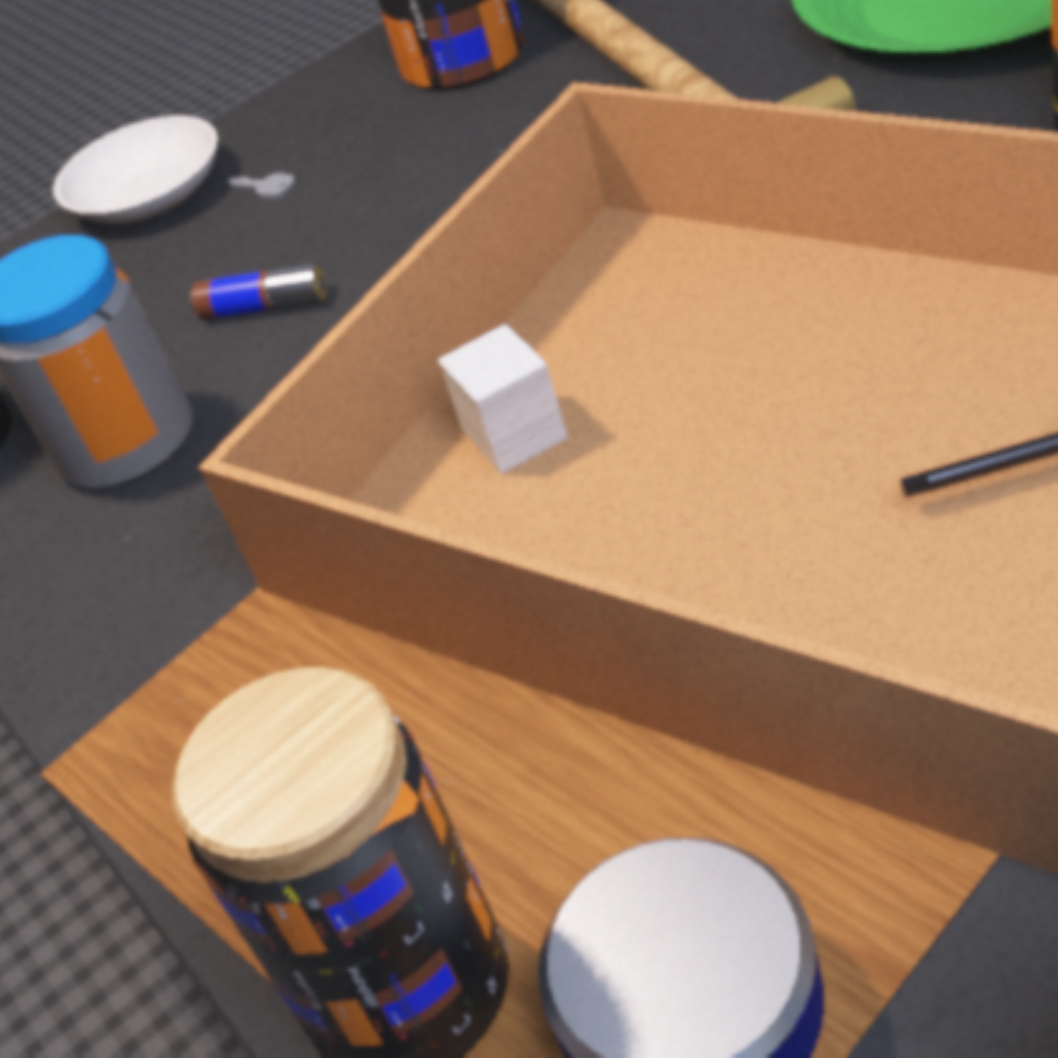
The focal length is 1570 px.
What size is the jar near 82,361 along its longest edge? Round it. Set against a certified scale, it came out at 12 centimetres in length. 12 centimetres
